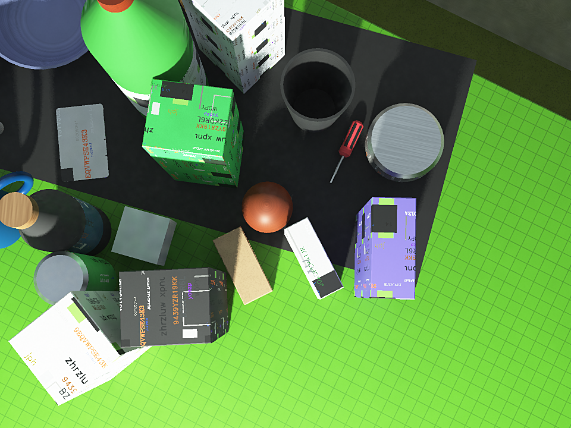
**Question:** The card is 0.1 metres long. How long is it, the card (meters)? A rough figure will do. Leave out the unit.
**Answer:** 0.1

